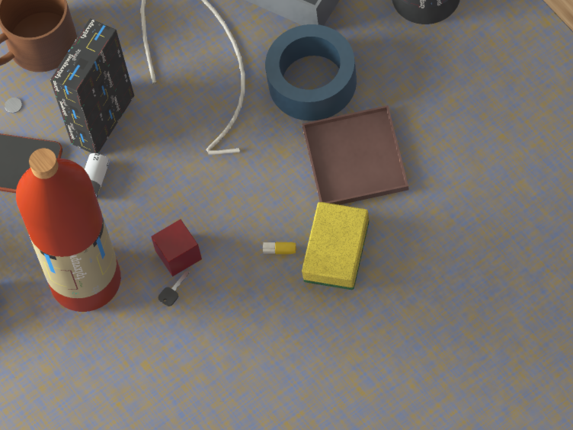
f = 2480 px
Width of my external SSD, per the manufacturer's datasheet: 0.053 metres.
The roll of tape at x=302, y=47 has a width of 0.1 metres.
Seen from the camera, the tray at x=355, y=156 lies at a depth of 3.1 metres.
